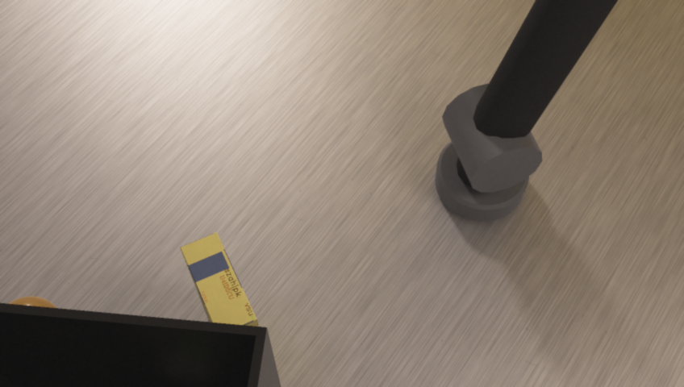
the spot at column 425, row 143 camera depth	1.025 m.
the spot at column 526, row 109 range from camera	0.821 m.
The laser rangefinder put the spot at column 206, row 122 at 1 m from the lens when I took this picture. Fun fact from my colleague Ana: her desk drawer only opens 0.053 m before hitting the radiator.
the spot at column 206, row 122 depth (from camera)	1 m.
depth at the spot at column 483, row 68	1.042 m.
